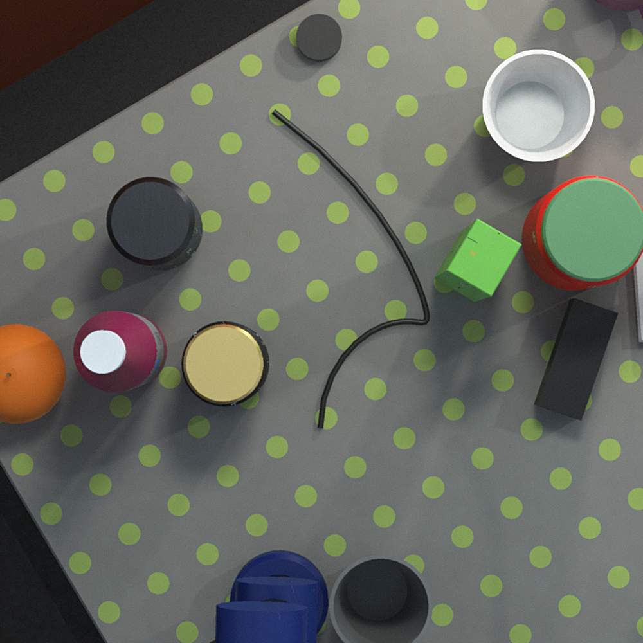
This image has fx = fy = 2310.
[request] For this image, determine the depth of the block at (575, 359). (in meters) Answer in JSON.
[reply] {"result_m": 1.8}
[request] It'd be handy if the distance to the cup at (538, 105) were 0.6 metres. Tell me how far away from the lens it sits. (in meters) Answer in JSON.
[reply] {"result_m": 1.83}
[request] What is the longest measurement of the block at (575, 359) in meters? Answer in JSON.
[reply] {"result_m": 0.09}
